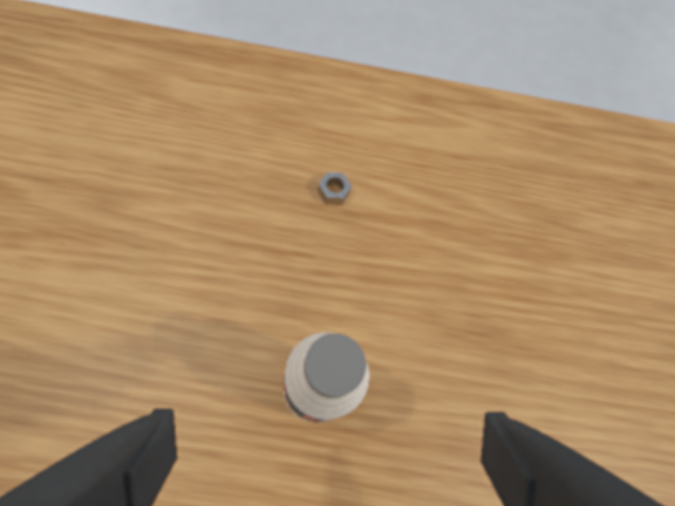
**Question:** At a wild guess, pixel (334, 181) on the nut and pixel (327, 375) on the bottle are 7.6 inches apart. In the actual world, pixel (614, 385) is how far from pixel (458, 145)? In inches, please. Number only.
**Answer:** 9.8

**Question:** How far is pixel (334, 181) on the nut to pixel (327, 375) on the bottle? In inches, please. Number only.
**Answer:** 8.7

